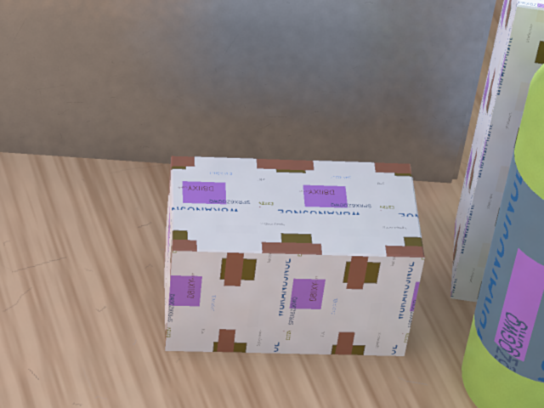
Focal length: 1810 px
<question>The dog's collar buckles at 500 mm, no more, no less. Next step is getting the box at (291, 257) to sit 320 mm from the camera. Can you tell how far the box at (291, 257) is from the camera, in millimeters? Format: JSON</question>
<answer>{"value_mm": 876}</answer>
